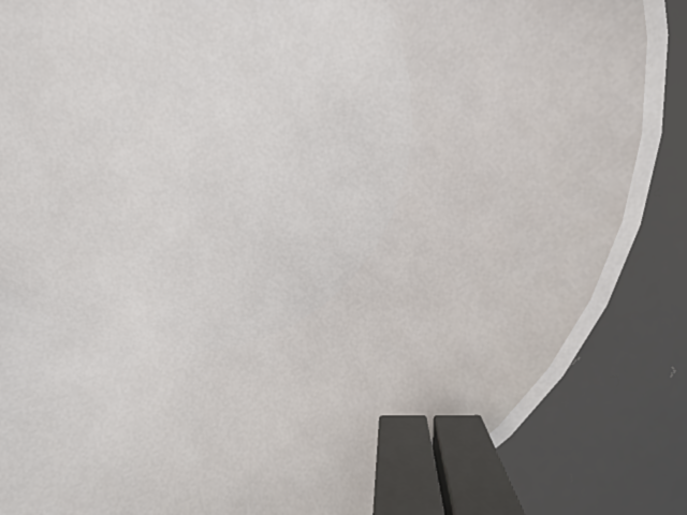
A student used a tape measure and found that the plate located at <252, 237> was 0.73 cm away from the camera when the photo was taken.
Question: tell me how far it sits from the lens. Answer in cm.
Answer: About 11 cm, going by the photo. Is 0.73 cm a typo?

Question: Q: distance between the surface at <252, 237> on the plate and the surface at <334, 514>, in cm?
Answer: ~5.4 cm

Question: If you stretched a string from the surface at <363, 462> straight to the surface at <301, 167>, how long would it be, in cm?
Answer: ~5.6 cm

